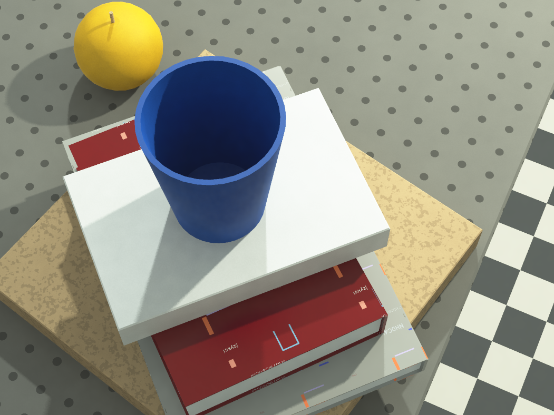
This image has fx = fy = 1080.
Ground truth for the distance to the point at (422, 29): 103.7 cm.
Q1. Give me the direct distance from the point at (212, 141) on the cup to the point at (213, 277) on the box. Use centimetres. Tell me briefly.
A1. 10 cm

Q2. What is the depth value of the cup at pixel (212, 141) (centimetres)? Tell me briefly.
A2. Depth: 79.1 cm.

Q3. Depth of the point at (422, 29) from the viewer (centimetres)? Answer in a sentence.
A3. It's 103.7 cm away.

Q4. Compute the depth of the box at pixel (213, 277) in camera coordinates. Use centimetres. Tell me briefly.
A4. 77.5 cm.

